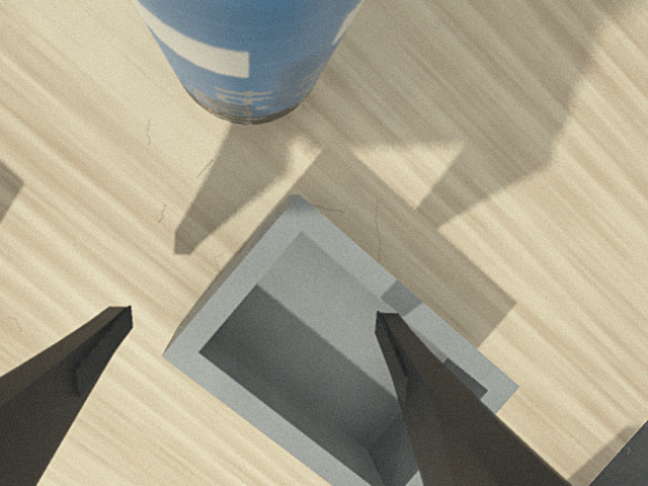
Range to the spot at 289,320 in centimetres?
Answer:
16 centimetres
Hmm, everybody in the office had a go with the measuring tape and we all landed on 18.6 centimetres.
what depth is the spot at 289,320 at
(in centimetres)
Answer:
18.6 centimetres
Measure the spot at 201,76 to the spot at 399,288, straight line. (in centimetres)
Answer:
9.7 centimetres
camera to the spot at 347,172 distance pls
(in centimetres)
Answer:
18.7 centimetres
